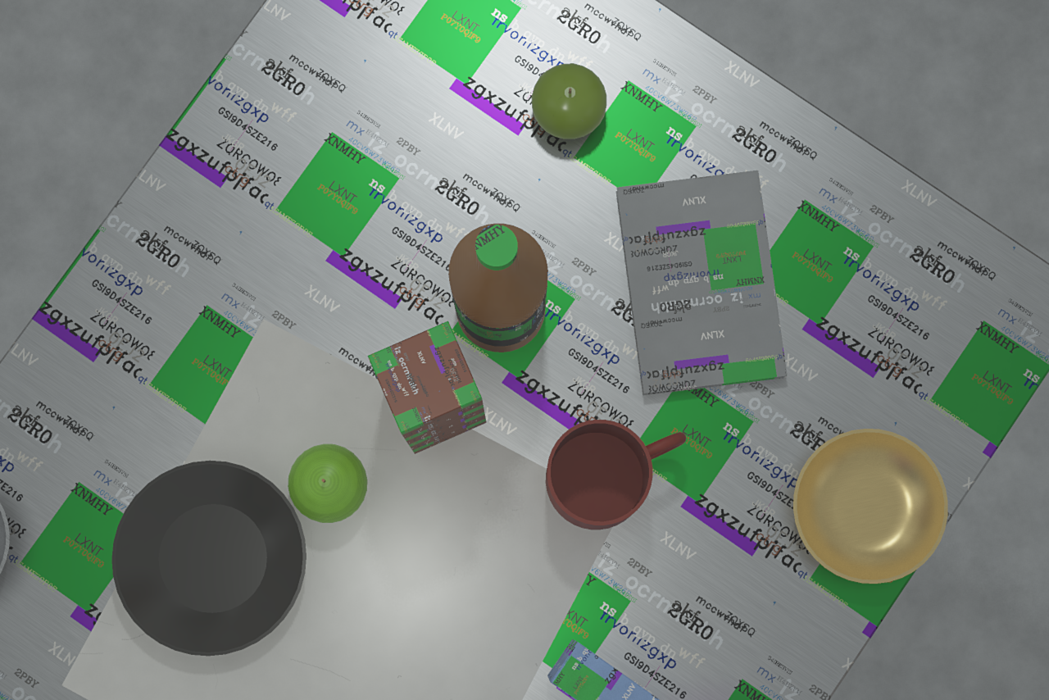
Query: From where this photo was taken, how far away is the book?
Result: Looks like 1.74 m.
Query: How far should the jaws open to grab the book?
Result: I'd put it at 0.12 m.
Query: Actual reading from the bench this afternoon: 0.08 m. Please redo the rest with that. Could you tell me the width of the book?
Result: 0.08 m wide.
